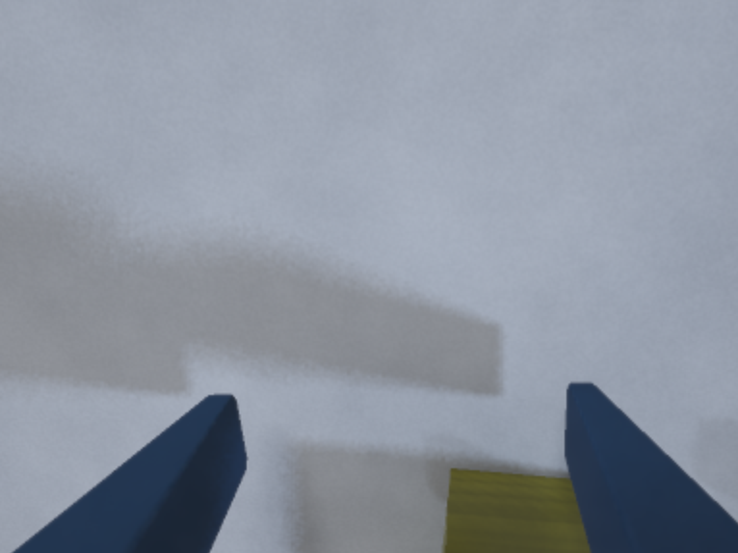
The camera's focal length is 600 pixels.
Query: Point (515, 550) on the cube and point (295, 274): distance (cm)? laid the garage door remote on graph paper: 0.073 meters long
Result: 7 centimeters
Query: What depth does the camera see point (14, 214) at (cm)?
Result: 13.3 centimeters
